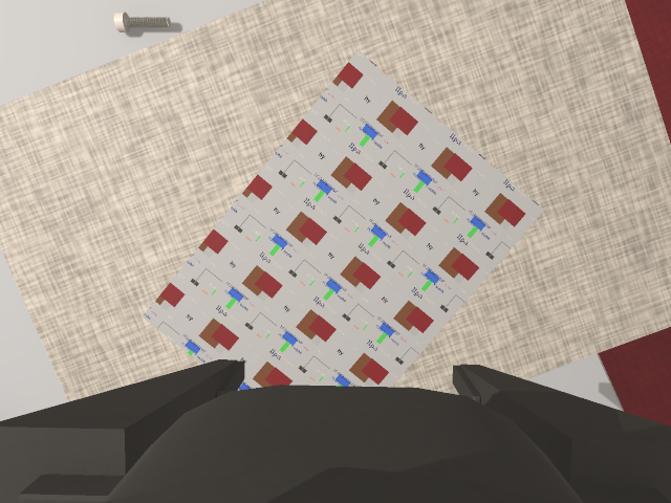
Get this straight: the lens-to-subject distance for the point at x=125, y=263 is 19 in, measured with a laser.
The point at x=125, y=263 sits 19 in from the camera.
